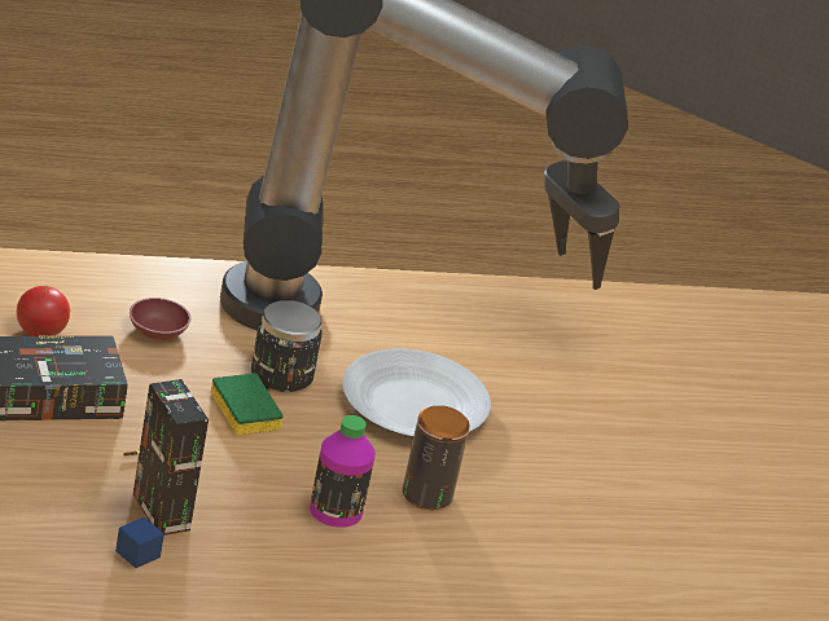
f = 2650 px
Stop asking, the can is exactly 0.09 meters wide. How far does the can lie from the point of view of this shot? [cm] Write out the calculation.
True size ≈ 9.0 cm (as stated)
Edge pixels: (411, 452), (460, 463)
Size in pixels = √((460 − 411)² + (463 − 452)²) = 50 px
Distance = focal length × true size ÷ size in pixels = 2650 × 9.0 ÷ 50 = 477.0 cm
